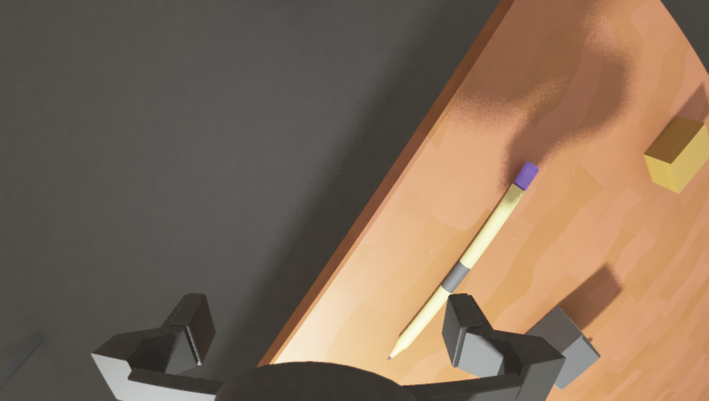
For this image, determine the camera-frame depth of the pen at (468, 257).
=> Maybe 18.4 centimetres.
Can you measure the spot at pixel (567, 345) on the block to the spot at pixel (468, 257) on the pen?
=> It comes to 8.9 centimetres.
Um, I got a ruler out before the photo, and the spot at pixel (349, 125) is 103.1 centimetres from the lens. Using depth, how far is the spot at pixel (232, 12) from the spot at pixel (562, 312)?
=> Straight line: 106.9 centimetres.
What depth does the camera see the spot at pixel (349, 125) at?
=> 103.1 centimetres, as you mentioned.
